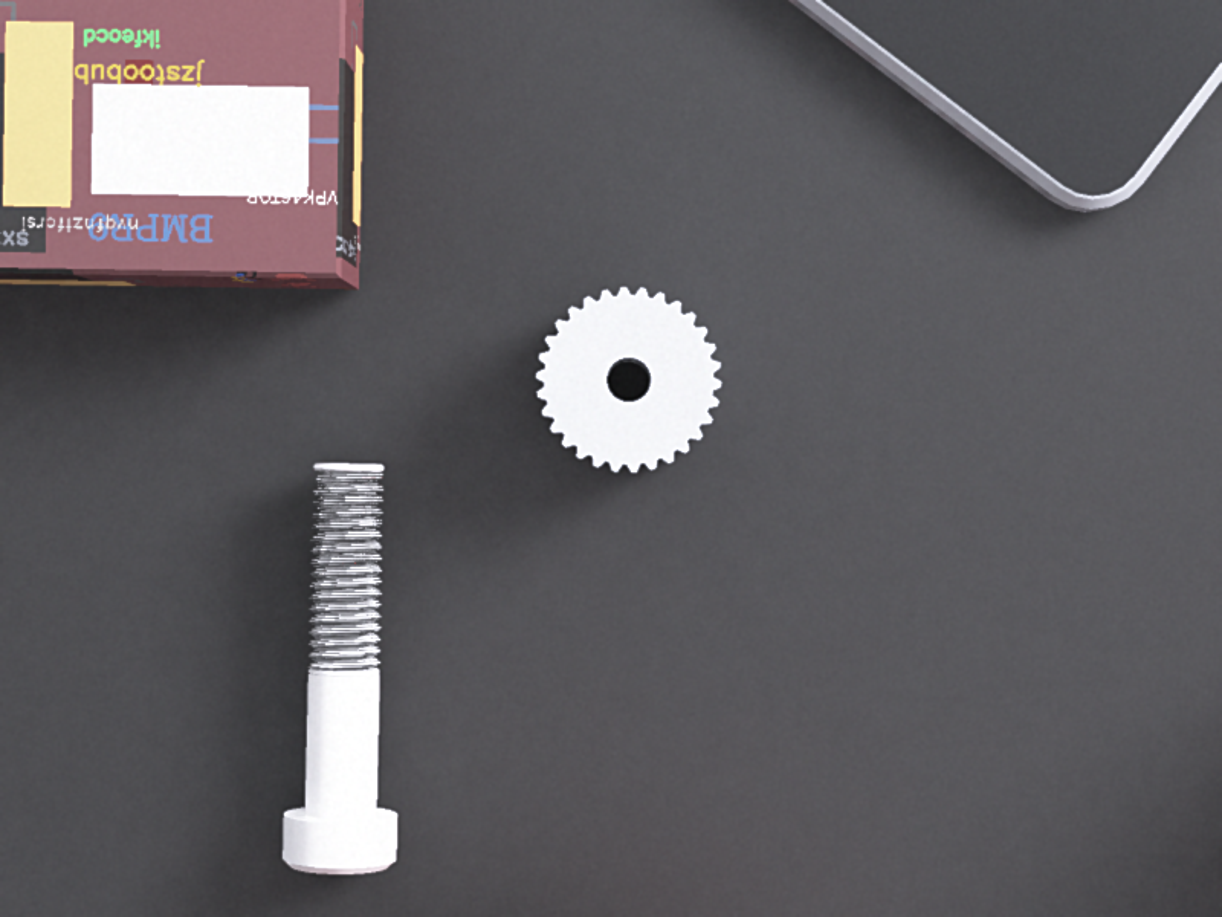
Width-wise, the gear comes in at 2.8 cm.
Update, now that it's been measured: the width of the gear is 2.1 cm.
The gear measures 2.1 cm across.
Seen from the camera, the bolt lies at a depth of 29.6 cm.
